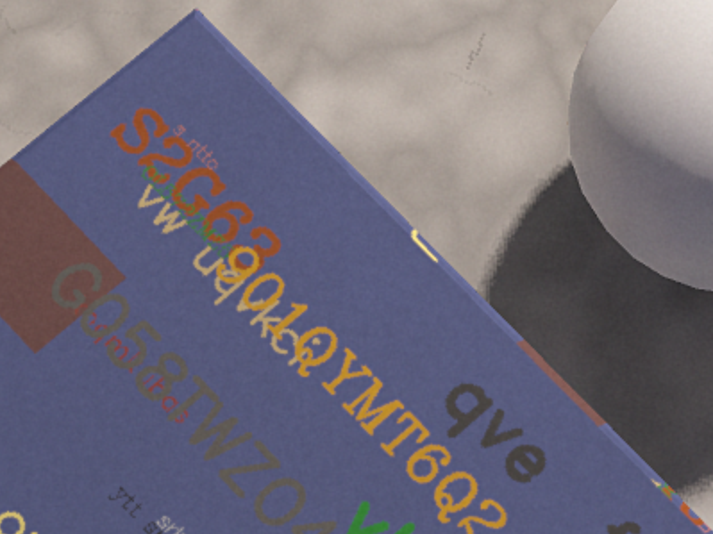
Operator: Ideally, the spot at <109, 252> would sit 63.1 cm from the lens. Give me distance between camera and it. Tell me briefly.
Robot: Somewhere near 25.4 cm.
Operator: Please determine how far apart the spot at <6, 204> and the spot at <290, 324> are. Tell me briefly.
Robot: 2.2 cm
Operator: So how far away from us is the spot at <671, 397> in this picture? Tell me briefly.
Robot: I'd say 45.5 cm.
